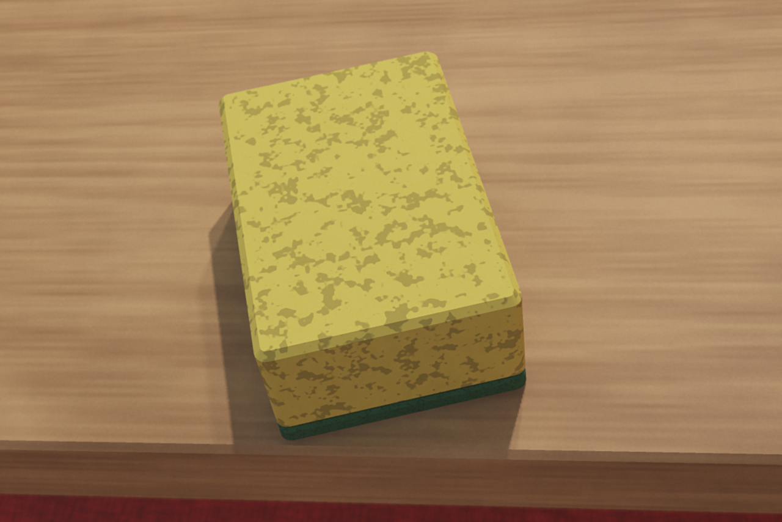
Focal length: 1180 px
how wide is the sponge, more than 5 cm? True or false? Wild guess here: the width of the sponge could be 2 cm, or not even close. True
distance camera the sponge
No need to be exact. About 33 cm
